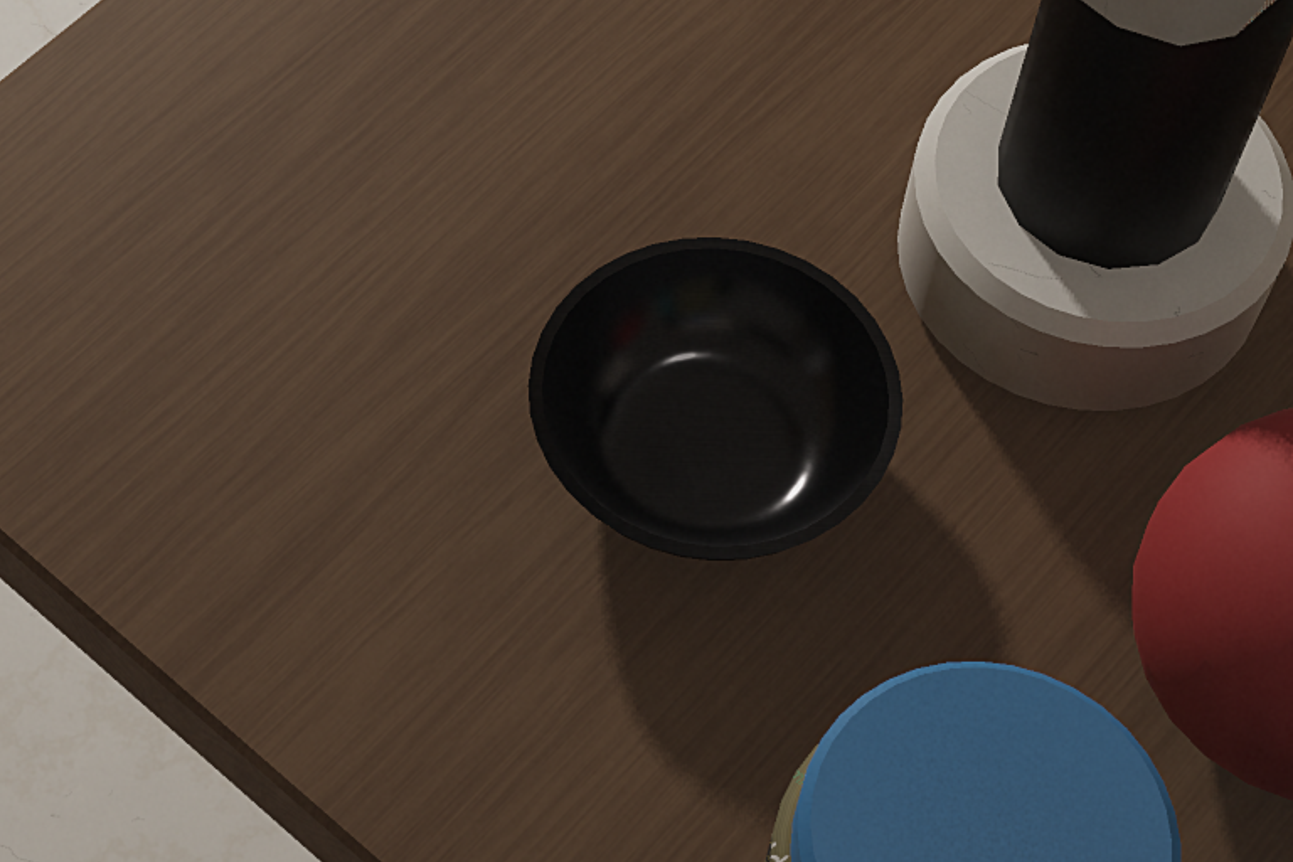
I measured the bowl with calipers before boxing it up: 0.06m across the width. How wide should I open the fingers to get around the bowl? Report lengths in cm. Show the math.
Physical span = 6.0 cm, as given
There's nothing to calculate: the width is 6.0 cm.
